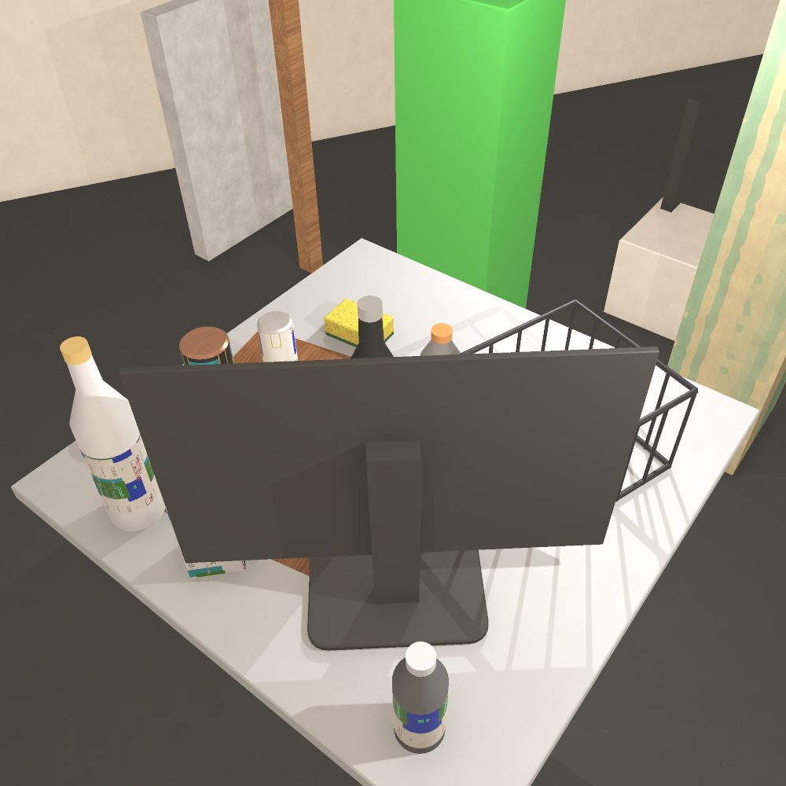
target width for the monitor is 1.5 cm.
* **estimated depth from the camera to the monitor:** 80.1 cm.
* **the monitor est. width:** 50 cm.
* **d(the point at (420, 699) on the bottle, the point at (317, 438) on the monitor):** 27.6 cm.
